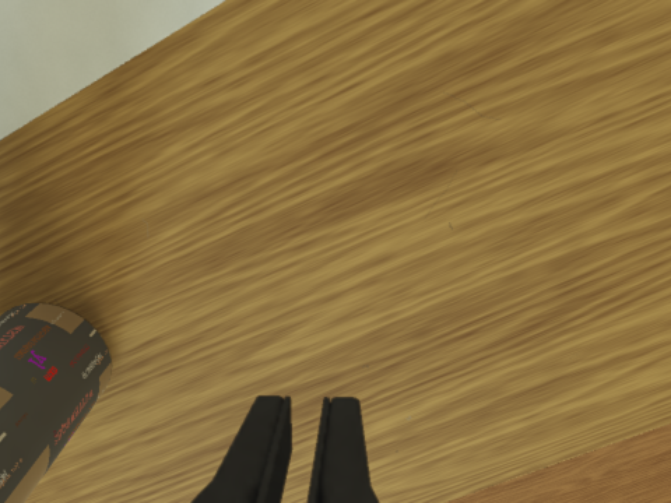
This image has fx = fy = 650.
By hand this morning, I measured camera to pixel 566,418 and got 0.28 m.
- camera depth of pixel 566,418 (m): 0.28
